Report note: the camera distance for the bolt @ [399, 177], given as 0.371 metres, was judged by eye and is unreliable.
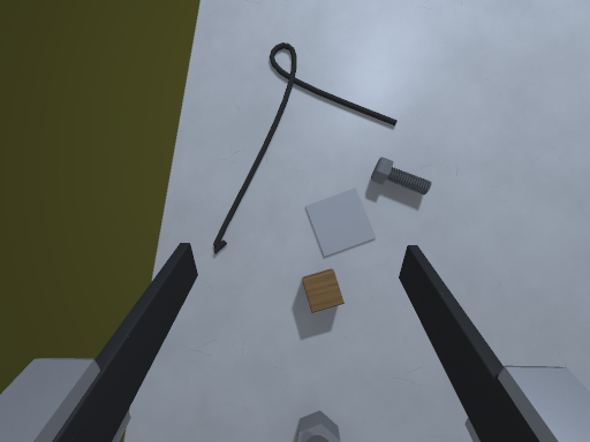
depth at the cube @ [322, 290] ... 0.235 metres
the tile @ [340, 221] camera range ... 0.272 metres
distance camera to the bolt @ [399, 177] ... 0.26 metres
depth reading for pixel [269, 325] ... 0.264 metres
